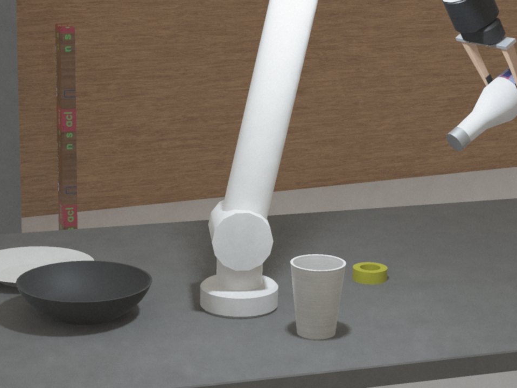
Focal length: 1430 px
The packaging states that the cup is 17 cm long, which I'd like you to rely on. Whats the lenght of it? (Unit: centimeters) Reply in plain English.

The overall length of the cup works out to 17 cm.

